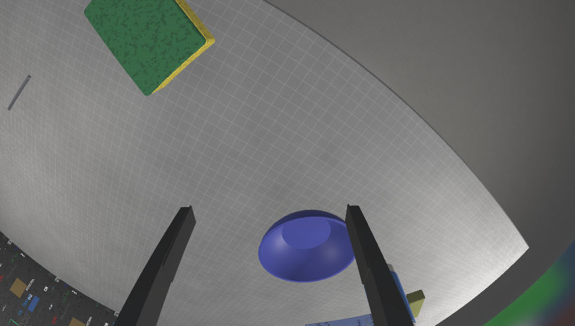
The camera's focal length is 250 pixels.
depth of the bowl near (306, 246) Approx. 0.305 m.
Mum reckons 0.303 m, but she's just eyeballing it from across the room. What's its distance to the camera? Approx. 0.305 m.
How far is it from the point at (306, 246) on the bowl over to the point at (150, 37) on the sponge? Approx. 0.283 m.
